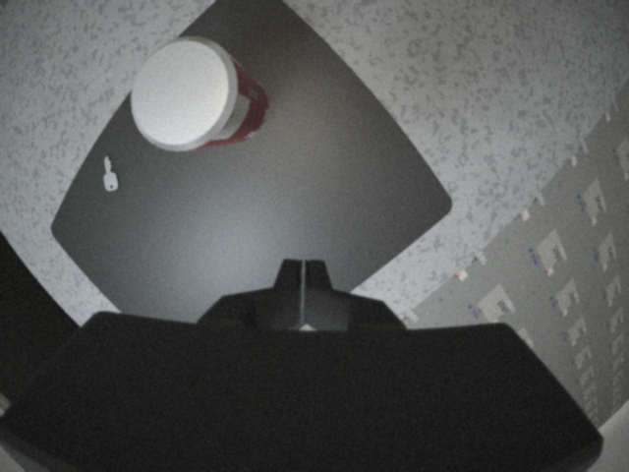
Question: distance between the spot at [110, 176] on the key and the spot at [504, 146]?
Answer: The distance from the spot at [110, 176] on the key to the spot at [504, 146] is 0.42m.

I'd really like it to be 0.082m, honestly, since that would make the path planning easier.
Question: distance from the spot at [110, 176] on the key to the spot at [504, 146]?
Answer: Taking depth into account, the spot at [110, 176] on the key and the spot at [504, 146] are 0.42m apart.

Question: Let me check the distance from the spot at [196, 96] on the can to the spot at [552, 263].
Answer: In the real scene, the spot at [196, 96] on the can and the spot at [552, 263] are separated by 1.464m, point to point.

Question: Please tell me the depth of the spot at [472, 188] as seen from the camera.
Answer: Along the camera's viewing axis, the spot at [472, 188] is 0.276m out.

